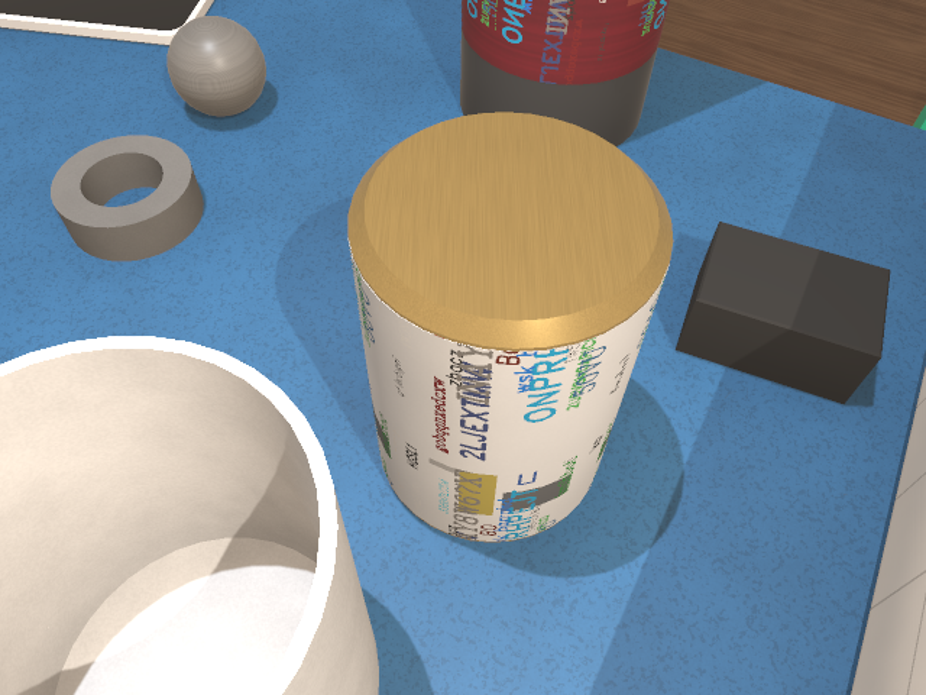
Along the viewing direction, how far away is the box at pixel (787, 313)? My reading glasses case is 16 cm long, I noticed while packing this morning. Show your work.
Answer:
Actual size ≈ 6.2 cm
Edge pixels: (694, 285), (881, 341)
Size in pixels = √((881 - 694)² + (341 - 285)²) = 195 px
Focal length ≈ 760 px
Distance = focal length · actual size / size in pixels = 760 · 6.2 / 195 = 24.2 cm
